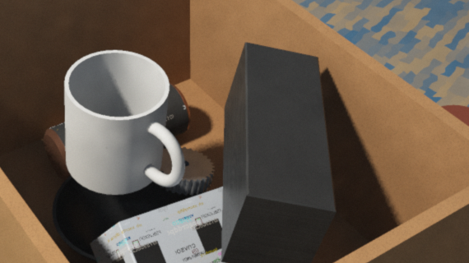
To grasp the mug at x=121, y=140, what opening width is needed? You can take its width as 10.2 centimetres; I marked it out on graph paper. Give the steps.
Real size = 10.2 cm, as given
No estimate is needed, so the answer is 10.2 cm.
